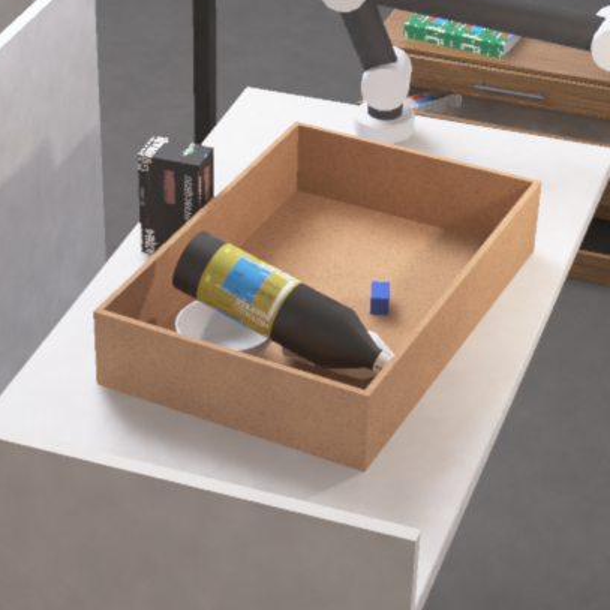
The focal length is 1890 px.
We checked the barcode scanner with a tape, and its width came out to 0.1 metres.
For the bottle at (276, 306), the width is 0.08 metres.
